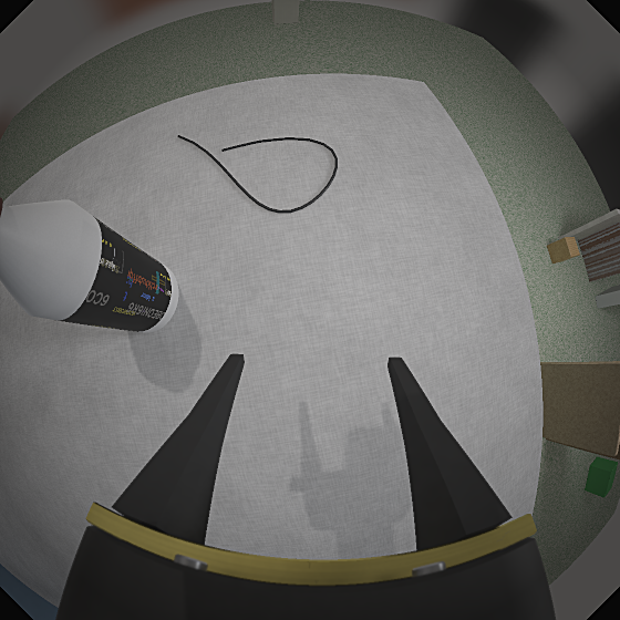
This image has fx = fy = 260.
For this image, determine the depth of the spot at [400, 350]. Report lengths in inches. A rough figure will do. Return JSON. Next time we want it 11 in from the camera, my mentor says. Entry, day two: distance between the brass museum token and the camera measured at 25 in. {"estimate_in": 8}
